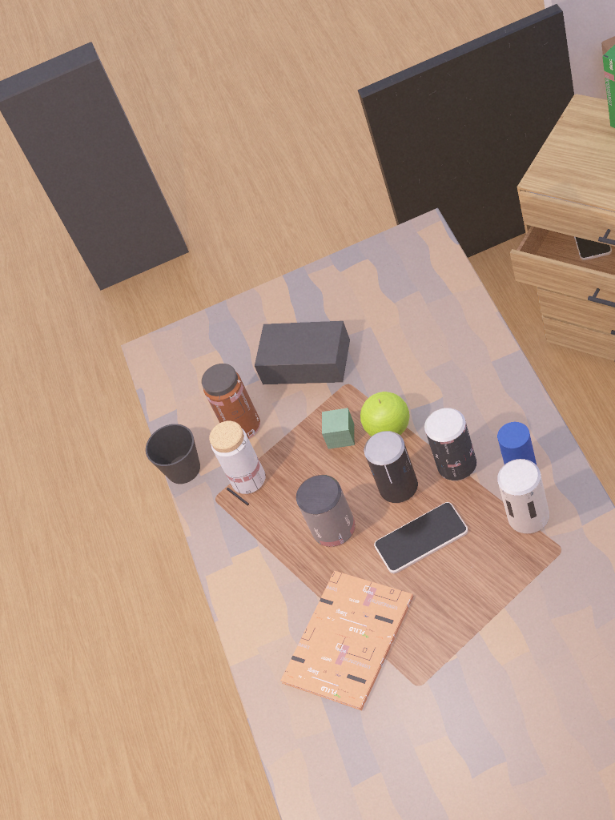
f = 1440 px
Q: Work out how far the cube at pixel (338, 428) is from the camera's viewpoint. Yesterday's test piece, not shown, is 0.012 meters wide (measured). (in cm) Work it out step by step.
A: Real size ≈ 5.3 cm
Edge pixels: (322, 430), (353, 426)
Size in the image = √((353 - 322)² + (430 - 426)²) = 31 px
Depth = focal length × real size / size in the image = 1440 × 5.3 / 31 = 246.2 cm
